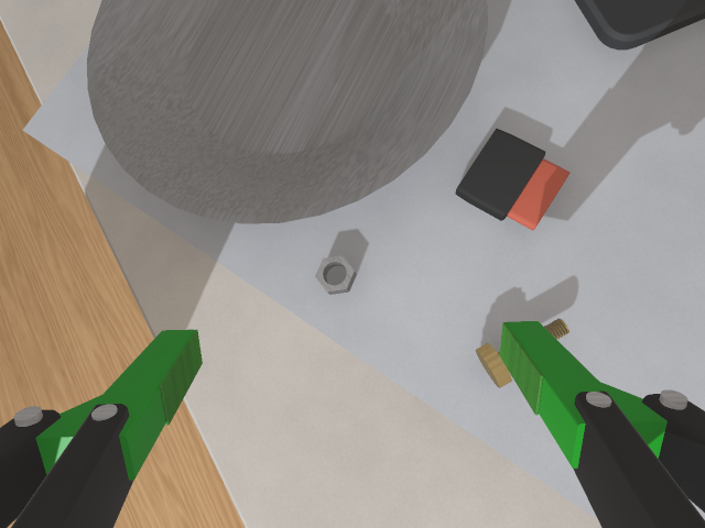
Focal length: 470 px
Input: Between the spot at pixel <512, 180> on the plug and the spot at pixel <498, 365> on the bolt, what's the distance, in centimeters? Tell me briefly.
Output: 6.7cm or so.
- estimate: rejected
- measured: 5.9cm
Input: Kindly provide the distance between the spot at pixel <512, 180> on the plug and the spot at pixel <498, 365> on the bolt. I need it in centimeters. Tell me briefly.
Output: Using the given value, 5.9cm.
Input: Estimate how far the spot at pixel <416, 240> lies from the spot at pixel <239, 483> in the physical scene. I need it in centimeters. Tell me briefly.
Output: 9.7cm
